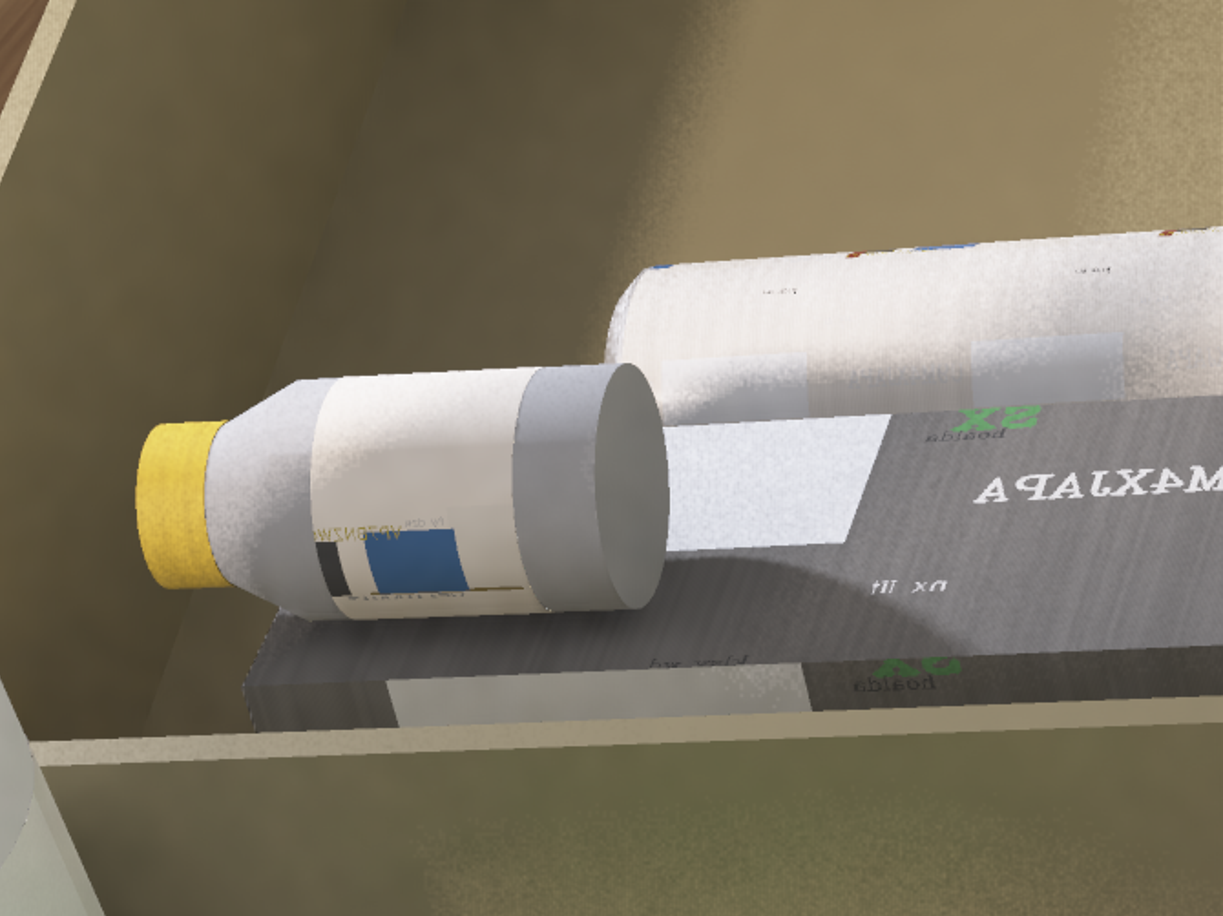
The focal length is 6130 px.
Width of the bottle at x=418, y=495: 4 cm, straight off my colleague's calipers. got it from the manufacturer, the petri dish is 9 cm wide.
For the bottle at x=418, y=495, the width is 4 cm.
